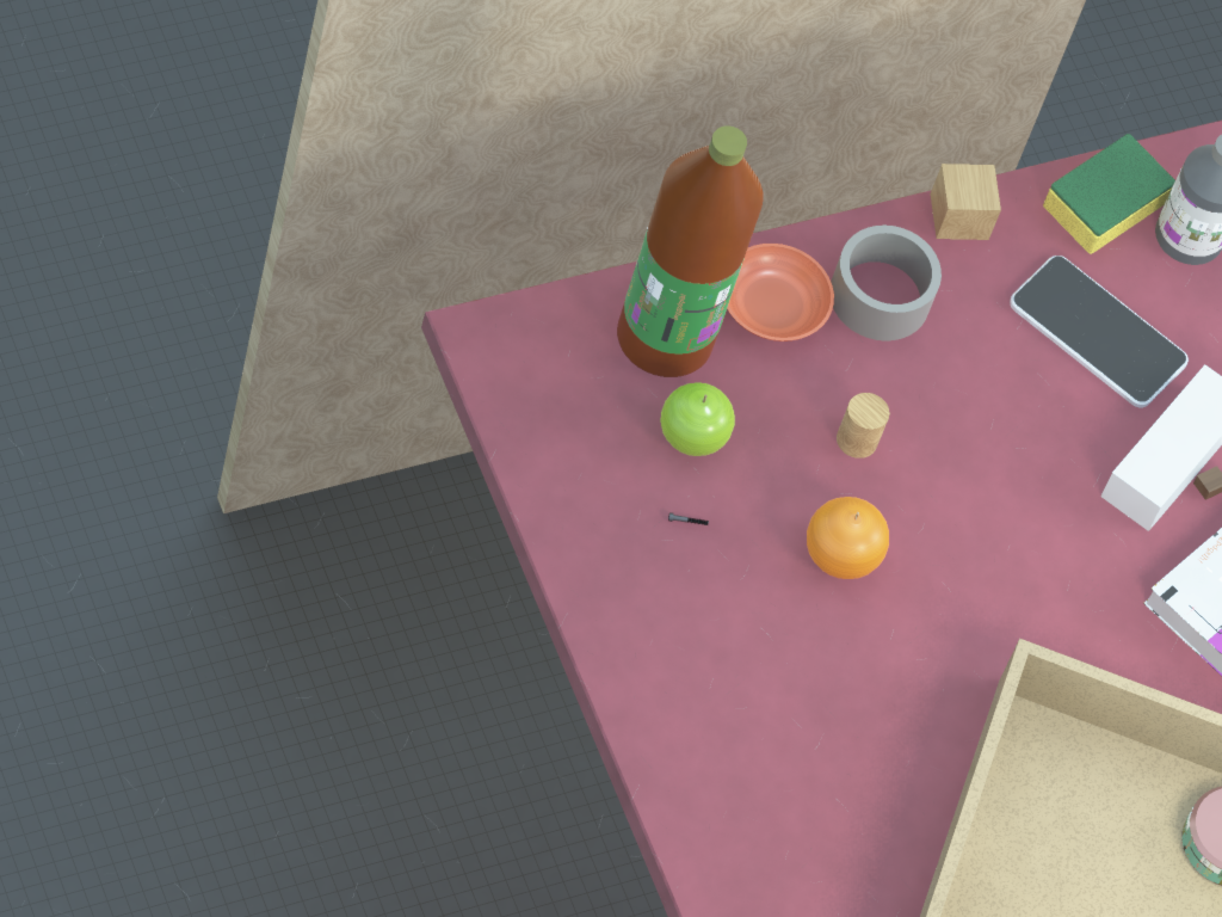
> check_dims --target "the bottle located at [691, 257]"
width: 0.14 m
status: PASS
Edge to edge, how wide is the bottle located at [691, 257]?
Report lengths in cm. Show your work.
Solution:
Physical size = 14.0 cm (as stated)
Answer: 14.0 cm
